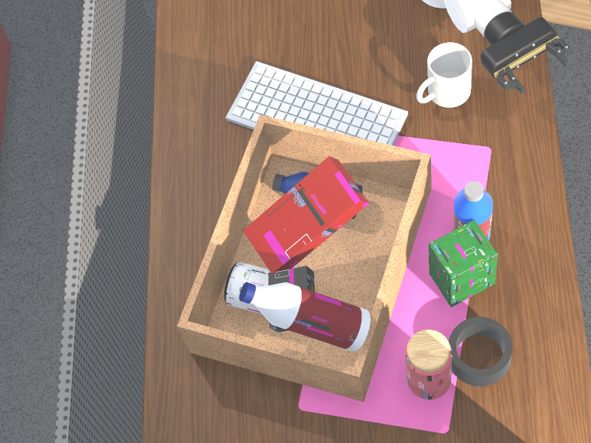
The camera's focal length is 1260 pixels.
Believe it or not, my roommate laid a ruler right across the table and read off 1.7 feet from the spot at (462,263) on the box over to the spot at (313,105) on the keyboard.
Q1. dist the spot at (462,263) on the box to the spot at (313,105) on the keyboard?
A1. 1.7 feet

